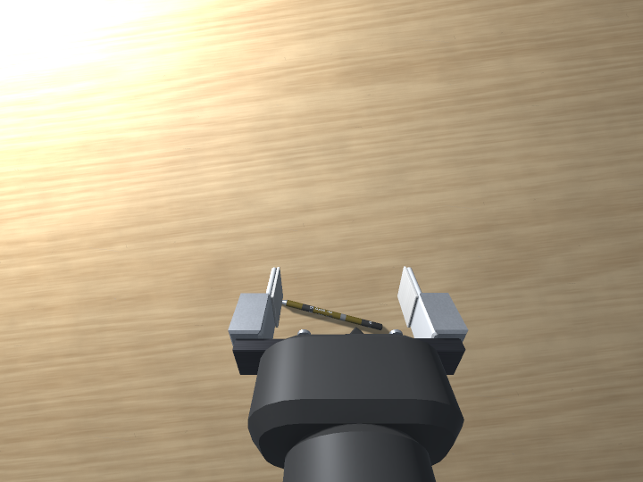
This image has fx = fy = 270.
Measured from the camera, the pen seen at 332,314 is 13.2 inches away.
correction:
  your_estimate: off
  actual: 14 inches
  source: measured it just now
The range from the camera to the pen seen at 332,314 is 14 inches.
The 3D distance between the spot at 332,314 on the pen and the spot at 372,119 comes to 11.1 inches.
